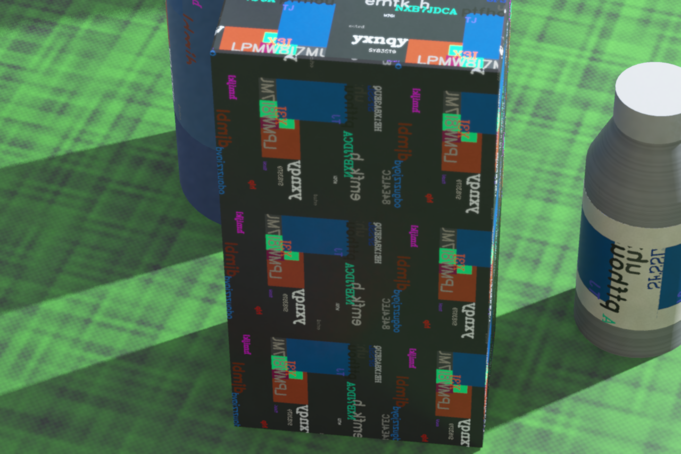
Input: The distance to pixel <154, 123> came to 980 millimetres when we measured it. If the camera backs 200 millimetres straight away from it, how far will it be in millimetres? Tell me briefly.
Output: Going by the figure you gave, it's 1180 millimetres.
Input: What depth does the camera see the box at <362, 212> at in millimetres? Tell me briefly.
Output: Seen from the camera, the box at <362, 212> lies at a depth of 769 millimetres.
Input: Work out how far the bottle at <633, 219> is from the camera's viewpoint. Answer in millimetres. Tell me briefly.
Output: The camera sees the bottle at <633, 219> at a depth of 828 millimetres.
